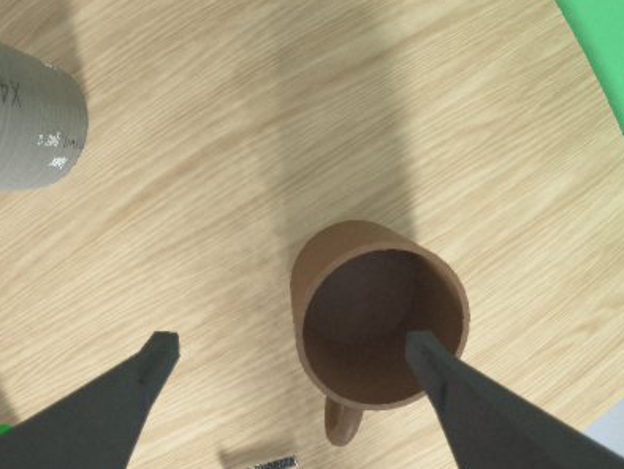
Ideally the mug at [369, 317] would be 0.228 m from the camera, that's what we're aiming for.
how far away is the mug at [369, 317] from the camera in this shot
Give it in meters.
0.269 m.
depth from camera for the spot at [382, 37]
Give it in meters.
0.252 m.
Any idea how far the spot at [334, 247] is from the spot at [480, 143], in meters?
0.121 m.
